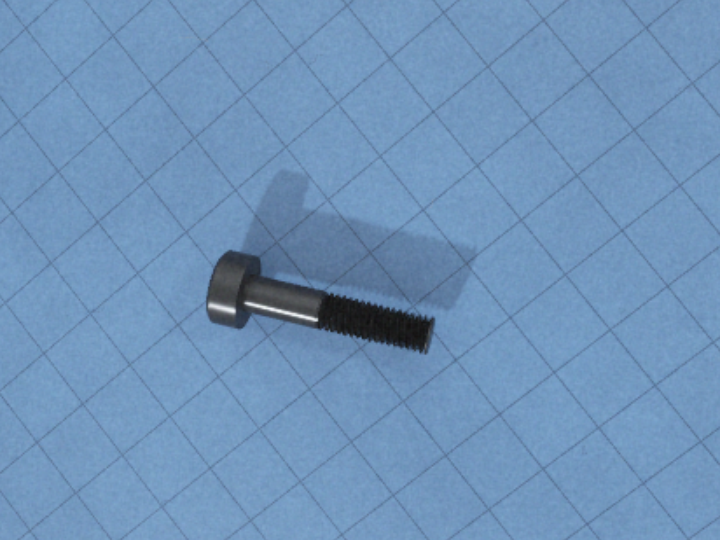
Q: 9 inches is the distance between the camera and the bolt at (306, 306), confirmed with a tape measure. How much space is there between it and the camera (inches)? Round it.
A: The stated value is 9 inches.
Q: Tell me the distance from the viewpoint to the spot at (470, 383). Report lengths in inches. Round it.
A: 9 inches from the camera.
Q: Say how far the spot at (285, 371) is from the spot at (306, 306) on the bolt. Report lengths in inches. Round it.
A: Straight line: 1 inch.
